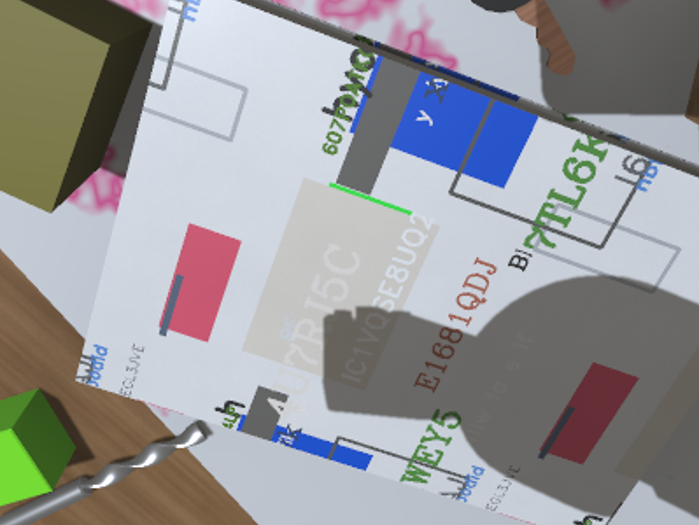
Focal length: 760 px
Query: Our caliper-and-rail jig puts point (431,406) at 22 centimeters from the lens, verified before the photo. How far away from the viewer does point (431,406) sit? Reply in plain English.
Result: Depth: 22 centimeters.
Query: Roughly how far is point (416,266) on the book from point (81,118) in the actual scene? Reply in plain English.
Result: Straight line: 9 centimeters.
